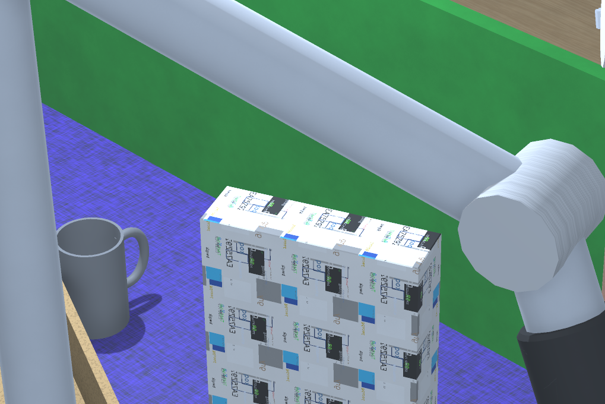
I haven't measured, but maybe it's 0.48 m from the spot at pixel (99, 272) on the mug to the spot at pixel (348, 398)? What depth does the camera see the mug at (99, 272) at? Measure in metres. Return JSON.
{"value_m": 2.1}
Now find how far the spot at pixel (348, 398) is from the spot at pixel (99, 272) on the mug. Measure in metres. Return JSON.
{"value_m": 0.37}
